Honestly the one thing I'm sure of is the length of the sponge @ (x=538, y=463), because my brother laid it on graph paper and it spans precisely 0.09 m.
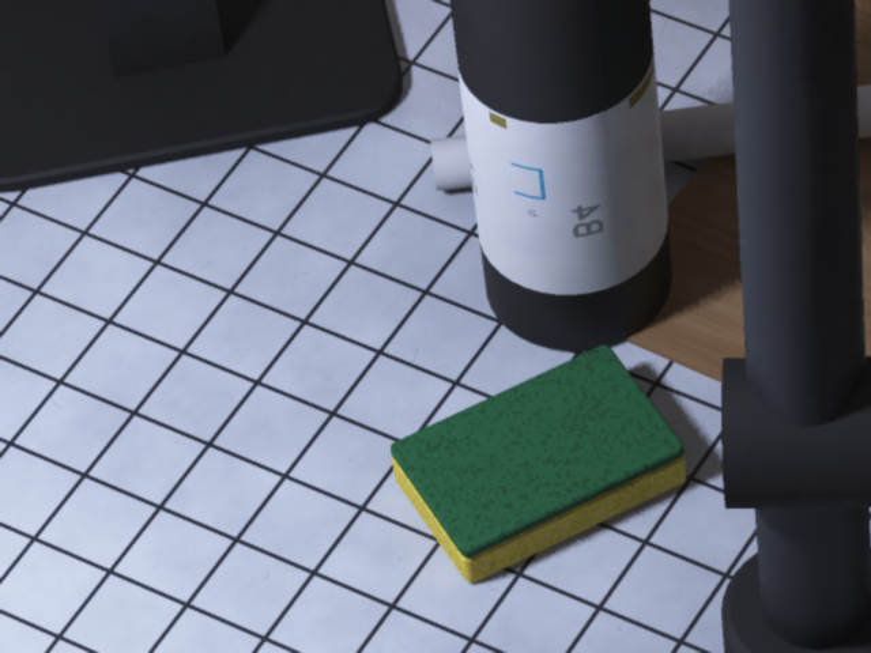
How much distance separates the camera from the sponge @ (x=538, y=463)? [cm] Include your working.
Real size = 9.0 cm (given)
Endpoints: (422, 517), (654, 407)
Size in the image = √((654 - 422)² + (517 - 407)²) = 257 px
Focal length ≈ 5080 px
Distance from the camera = focal length × real size / size in the image = 5080 × 9.0 / 257 = 177.9 cm
